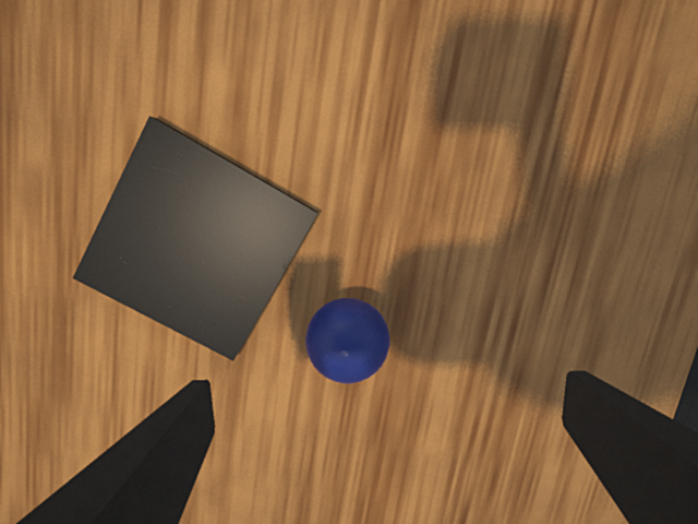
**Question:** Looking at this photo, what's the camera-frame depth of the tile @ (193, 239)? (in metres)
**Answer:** Roughly 0.19 metres

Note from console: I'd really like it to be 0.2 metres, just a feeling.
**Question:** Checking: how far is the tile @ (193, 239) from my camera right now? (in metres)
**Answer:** Roughly 0.19 metres

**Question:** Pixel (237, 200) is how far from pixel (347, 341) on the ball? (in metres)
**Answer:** Roughly 0.079 metres

